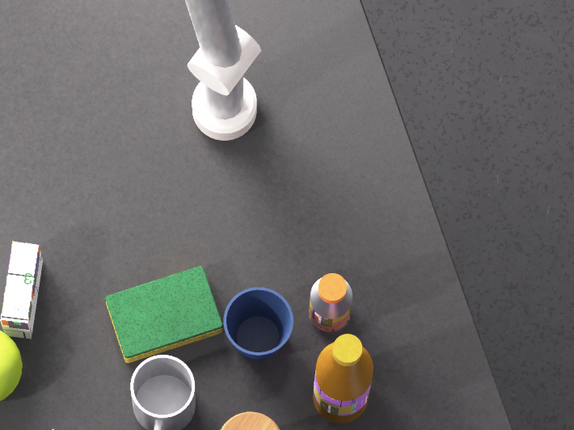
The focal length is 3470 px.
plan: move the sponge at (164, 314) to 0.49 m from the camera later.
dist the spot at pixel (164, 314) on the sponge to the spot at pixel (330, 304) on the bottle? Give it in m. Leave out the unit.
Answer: 0.19
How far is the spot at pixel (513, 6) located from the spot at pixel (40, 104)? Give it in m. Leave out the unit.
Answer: 0.91
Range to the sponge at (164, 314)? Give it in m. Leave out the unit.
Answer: 3.73
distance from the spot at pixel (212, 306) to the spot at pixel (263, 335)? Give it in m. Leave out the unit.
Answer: 0.07
